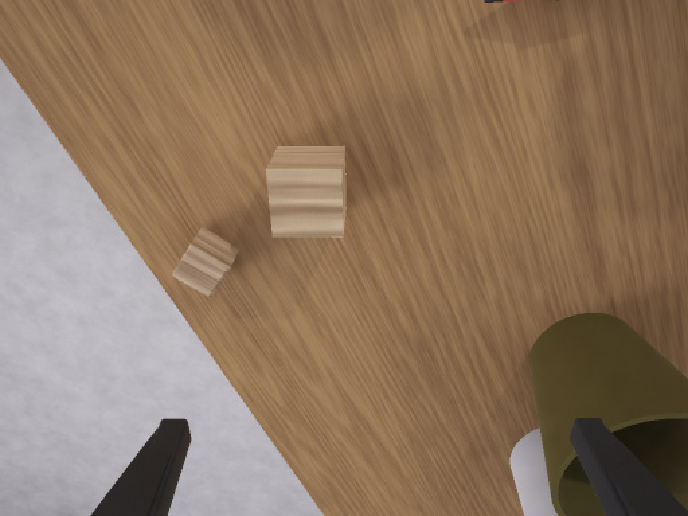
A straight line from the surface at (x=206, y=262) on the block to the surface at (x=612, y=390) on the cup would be 19.3 cm long.
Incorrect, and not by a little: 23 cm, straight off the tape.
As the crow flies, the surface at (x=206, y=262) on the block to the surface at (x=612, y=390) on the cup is 23 cm.
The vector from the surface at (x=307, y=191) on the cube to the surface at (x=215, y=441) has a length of 166.5 cm.
